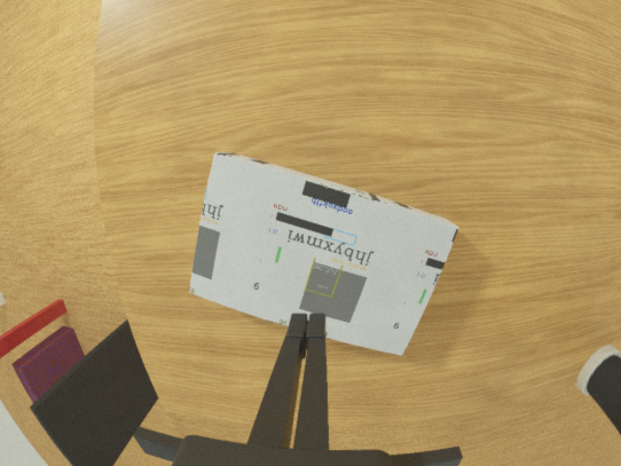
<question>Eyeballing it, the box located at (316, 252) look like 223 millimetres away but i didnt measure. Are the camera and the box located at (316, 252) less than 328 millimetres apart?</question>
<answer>Yes.</answer>
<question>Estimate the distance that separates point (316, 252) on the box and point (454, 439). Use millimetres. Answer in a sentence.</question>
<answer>Measured in 3D, the distance from point (316, 252) on the box to point (454, 439) is 1773 millimetres.</answer>
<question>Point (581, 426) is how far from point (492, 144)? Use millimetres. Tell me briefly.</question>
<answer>Point (492, 144) and point (581, 426) are 2601 millimetres apart.</answer>
